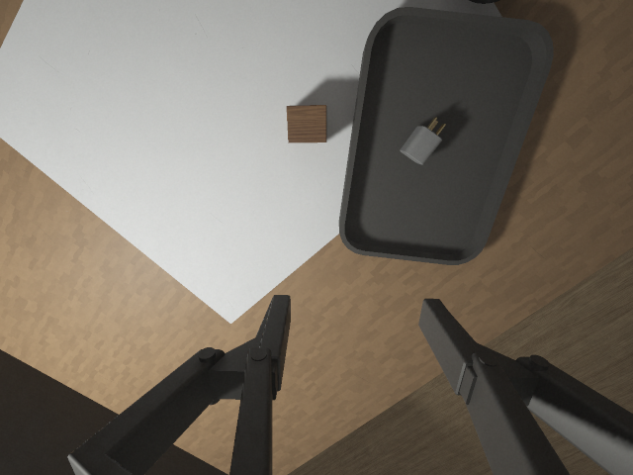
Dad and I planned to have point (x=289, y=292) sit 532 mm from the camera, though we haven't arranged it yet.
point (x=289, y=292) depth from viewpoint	432 mm
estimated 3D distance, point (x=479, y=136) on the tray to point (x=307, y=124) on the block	211 mm
